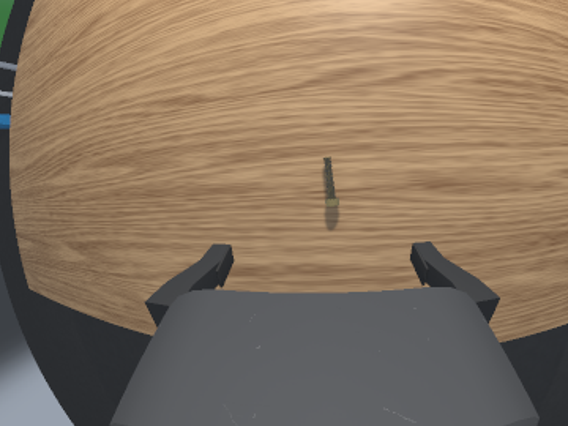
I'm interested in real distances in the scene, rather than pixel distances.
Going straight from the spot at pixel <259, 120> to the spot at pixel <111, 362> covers 254 cm.
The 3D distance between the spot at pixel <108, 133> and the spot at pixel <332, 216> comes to 30 cm.
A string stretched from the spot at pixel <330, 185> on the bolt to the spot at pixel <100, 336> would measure 243 cm.
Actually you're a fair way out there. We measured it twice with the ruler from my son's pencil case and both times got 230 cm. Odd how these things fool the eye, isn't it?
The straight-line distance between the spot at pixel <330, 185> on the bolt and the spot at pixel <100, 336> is 230 cm.
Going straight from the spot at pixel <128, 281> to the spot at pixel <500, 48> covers 49 cm.
